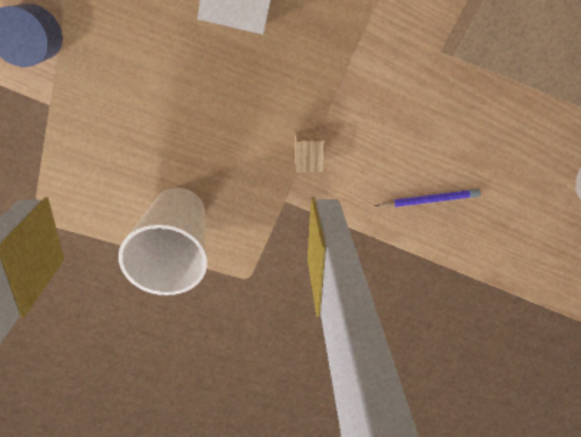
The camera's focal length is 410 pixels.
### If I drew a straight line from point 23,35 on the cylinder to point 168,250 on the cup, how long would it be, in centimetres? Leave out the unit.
23.3

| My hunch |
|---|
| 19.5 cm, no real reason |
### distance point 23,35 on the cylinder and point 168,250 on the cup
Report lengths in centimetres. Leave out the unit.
23.3

